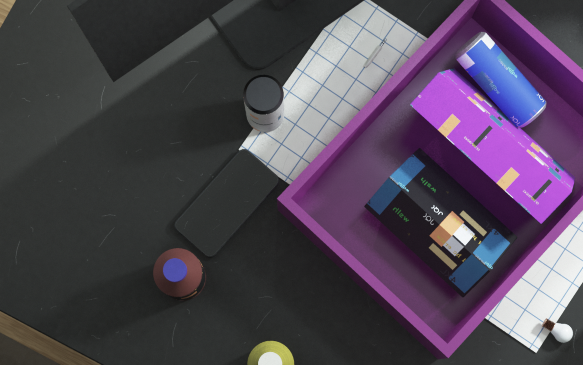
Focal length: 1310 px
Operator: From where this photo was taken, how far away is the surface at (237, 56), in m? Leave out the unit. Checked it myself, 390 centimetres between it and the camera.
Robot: 3.9
